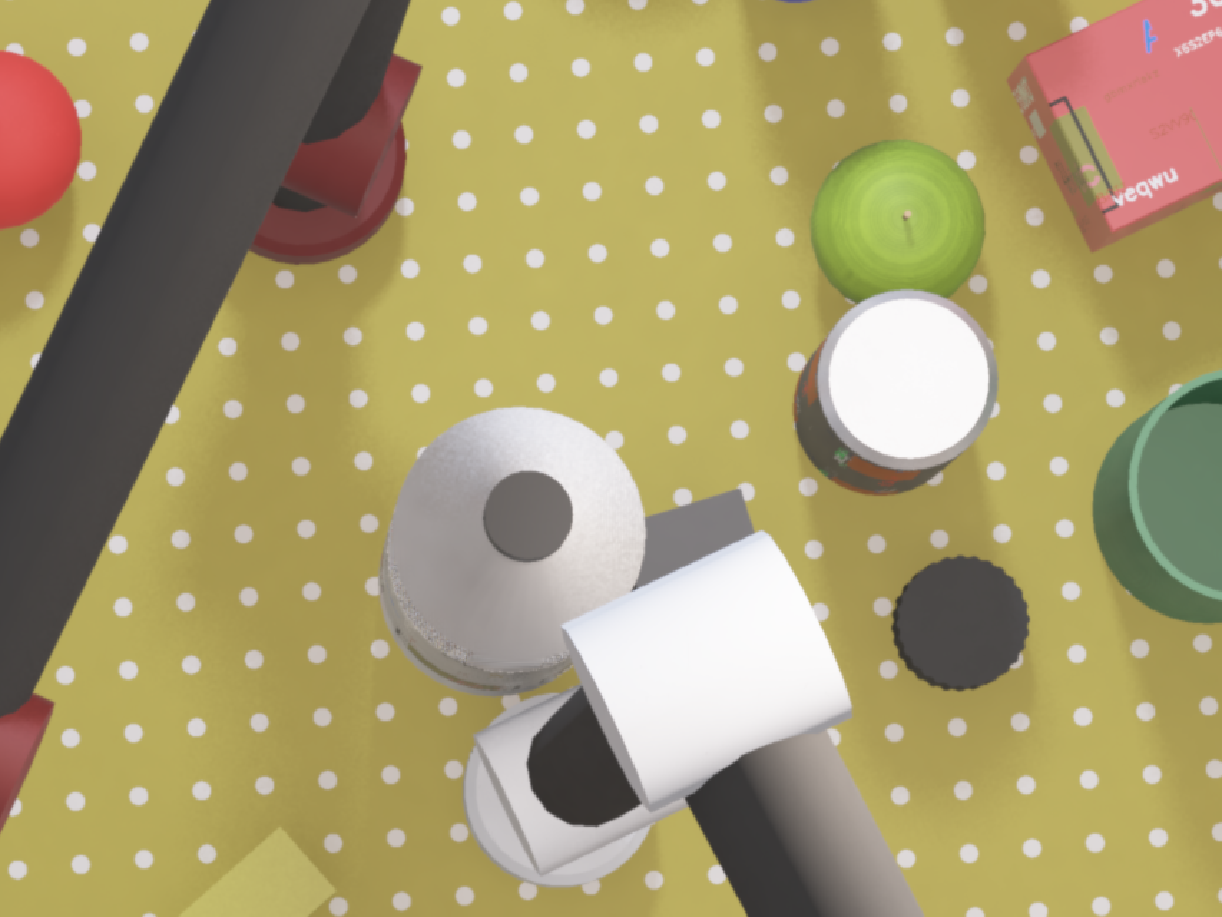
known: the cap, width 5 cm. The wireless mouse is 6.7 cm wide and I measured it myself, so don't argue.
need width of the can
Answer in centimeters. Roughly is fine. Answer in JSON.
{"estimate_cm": 6}

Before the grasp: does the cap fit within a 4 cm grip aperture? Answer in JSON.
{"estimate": false}

